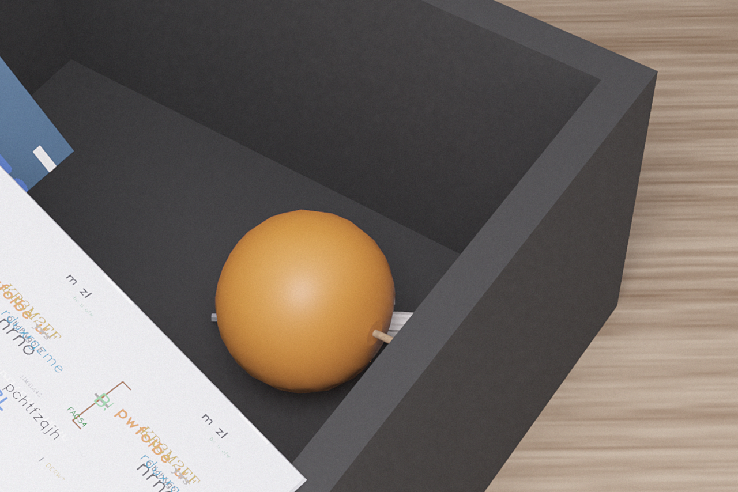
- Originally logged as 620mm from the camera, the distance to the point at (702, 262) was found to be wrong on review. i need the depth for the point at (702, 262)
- Approx. 614mm
